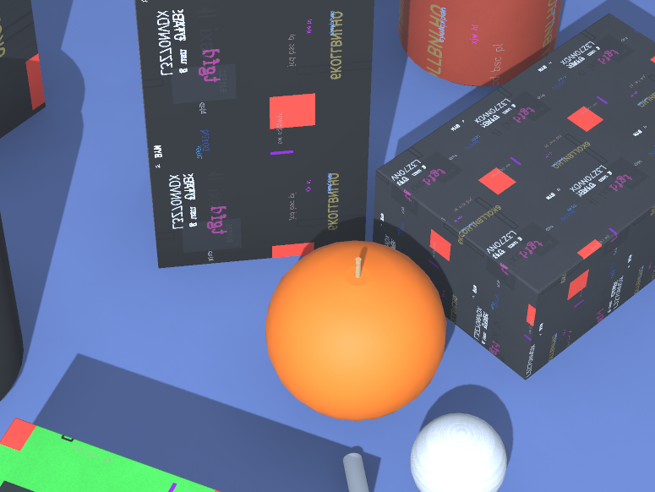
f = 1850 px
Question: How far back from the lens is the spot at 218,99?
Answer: 78.5cm

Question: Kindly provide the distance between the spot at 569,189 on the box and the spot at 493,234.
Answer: 4.4cm

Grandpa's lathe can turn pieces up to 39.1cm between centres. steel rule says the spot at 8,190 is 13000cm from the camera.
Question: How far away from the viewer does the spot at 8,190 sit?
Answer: About 89.4cm, going by the photo. Is 13000cm a typo?

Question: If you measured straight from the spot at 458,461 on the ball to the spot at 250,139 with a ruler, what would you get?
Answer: 16.9cm

